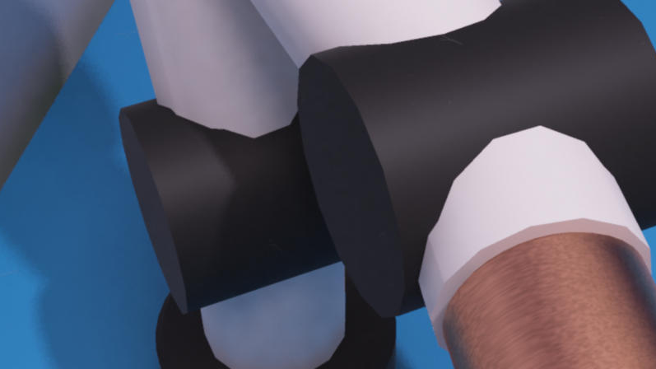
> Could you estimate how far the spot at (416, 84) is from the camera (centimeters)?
38.3 centimeters
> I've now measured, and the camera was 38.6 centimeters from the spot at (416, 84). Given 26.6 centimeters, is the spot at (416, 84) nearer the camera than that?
no
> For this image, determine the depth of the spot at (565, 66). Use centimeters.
39.5 centimeters
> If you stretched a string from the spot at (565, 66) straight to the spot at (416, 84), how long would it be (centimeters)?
5 centimeters
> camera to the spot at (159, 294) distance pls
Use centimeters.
68.4 centimeters
